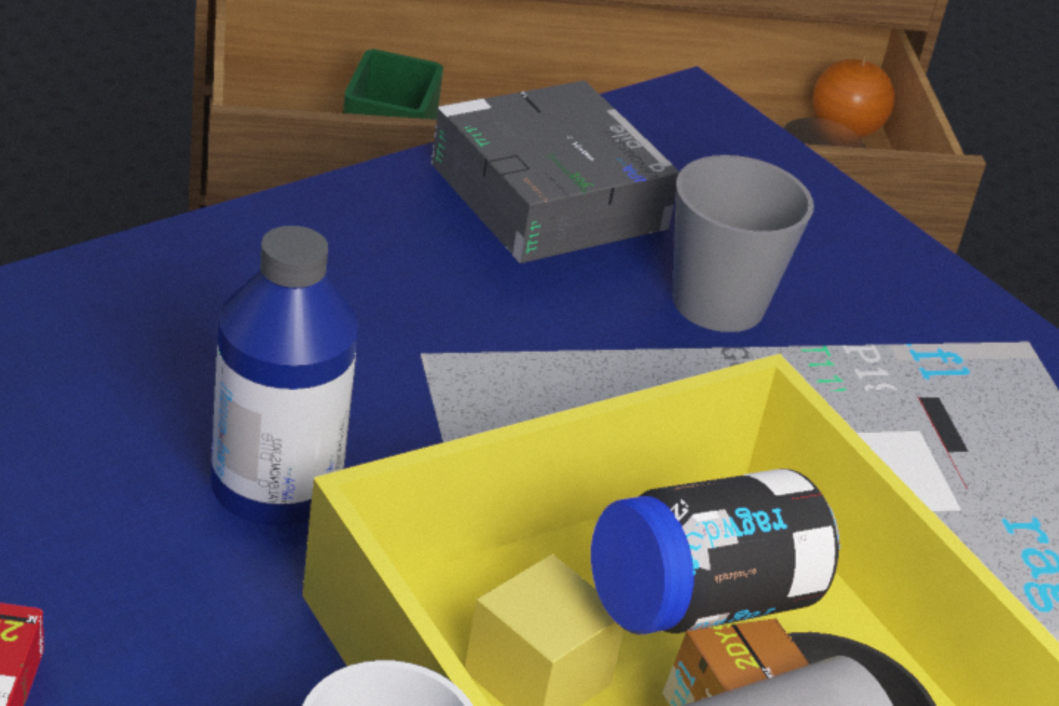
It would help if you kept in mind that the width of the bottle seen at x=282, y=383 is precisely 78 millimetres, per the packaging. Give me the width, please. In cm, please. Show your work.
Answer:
Real span ≈ 7.8 cm, as given
No estimate is needed, so the answer is 7.8 cm.
